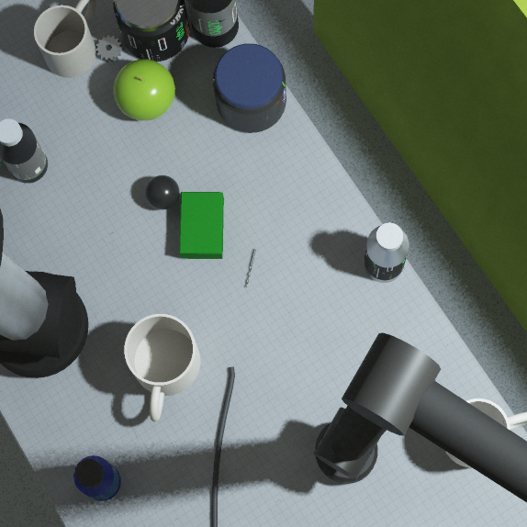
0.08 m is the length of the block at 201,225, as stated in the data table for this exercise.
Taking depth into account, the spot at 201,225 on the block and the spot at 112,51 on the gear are 0.26 m apart.
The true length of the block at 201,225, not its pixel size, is 0.08 m.
